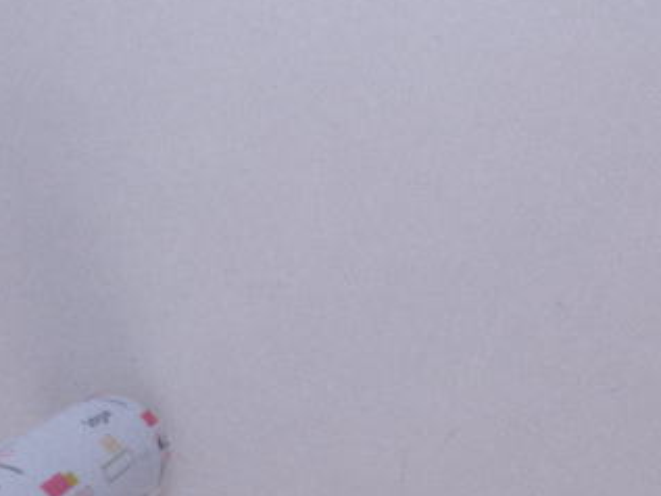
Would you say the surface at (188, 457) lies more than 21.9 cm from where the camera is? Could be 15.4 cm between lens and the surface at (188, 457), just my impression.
yep
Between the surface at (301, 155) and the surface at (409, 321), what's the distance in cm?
8.4 cm
